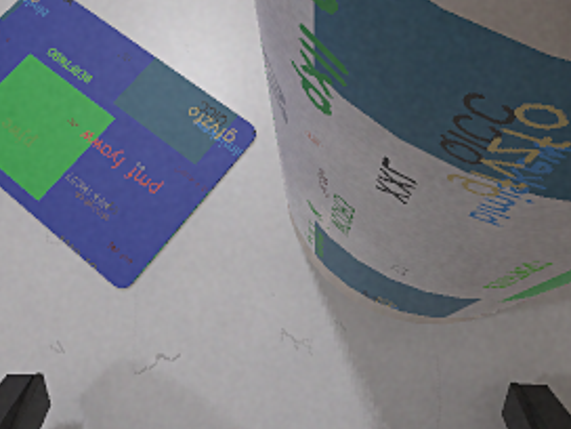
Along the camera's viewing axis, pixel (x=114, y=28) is 16.1 cm out.
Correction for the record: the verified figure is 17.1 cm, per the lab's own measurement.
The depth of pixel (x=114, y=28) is 17.1 cm.
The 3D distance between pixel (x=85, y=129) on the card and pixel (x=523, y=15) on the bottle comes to 15 cm.
